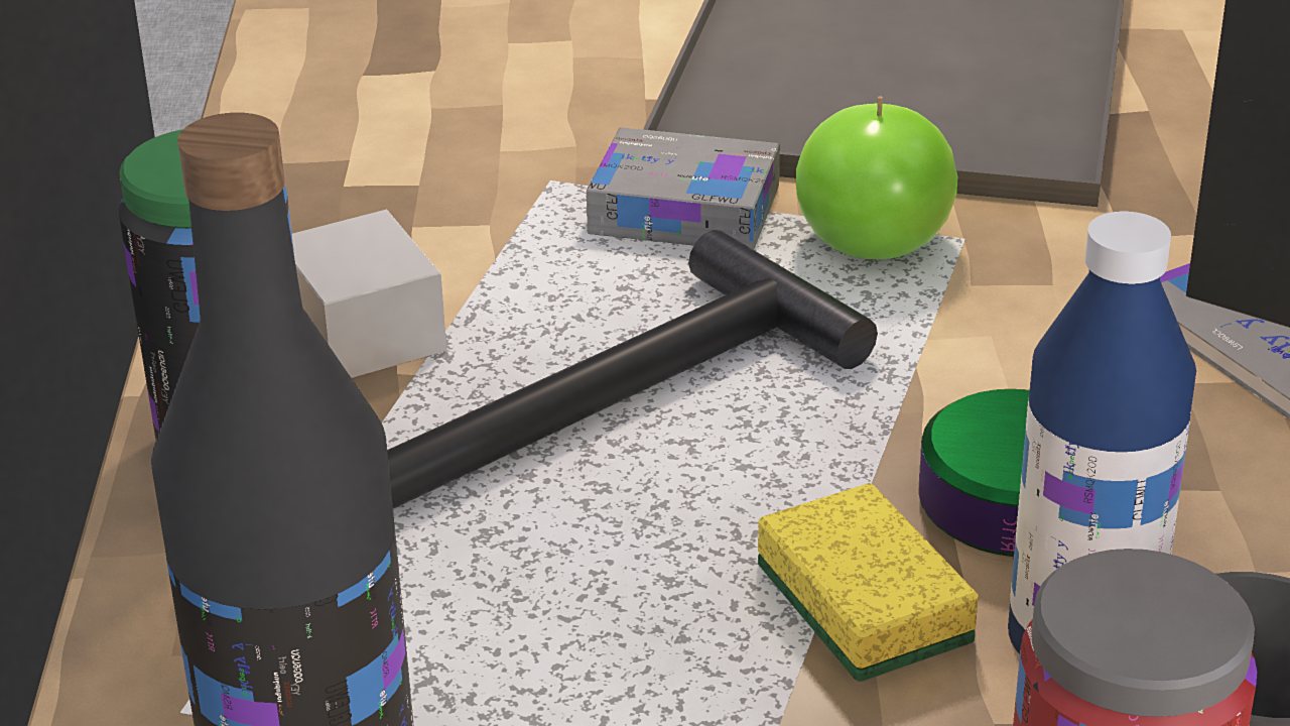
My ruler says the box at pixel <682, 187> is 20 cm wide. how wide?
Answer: 20 cm
